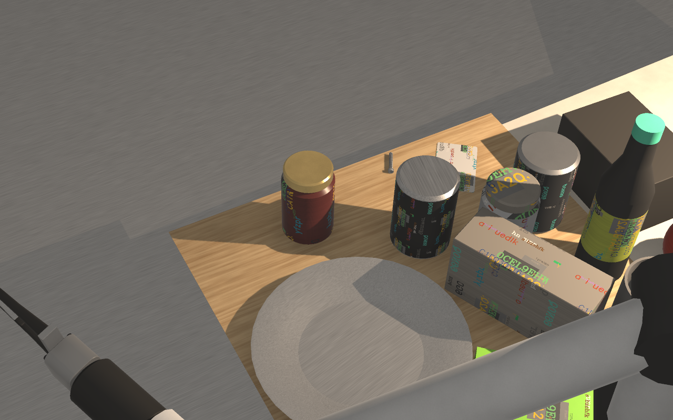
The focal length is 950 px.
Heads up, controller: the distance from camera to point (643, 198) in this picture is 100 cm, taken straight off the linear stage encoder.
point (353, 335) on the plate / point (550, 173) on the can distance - 29 cm
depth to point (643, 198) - 100 cm
